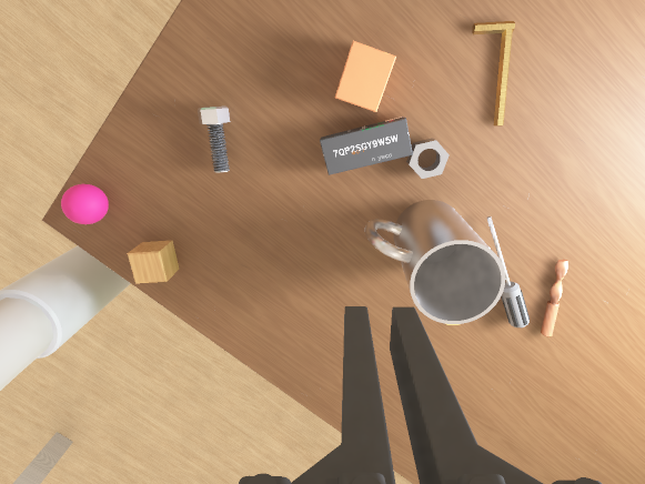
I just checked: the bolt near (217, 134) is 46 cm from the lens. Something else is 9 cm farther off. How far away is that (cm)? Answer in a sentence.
That would be 55 cm.

